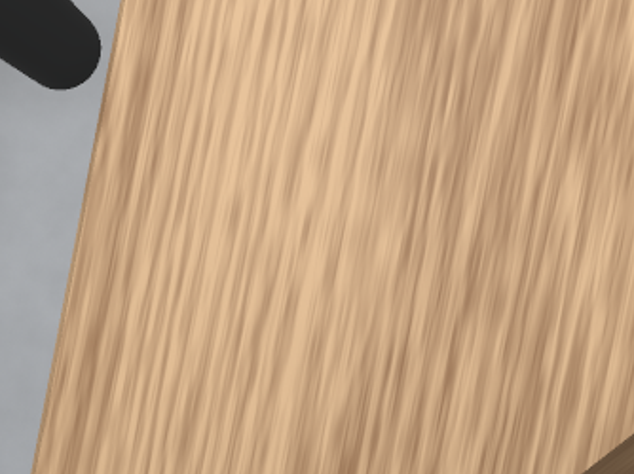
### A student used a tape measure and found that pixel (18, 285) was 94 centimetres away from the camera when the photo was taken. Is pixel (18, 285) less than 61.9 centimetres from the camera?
no

